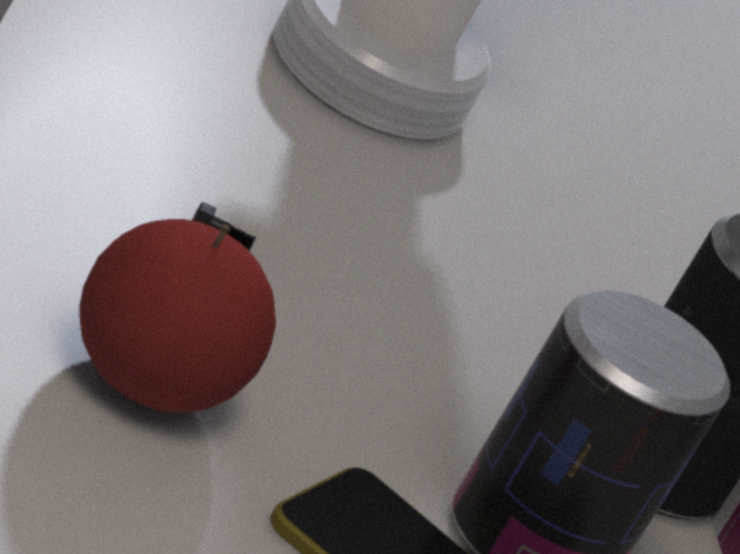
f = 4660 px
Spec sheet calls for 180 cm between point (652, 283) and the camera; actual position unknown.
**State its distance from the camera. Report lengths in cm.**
214

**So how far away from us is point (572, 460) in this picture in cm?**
185

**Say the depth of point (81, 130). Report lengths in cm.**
201

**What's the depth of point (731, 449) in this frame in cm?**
196

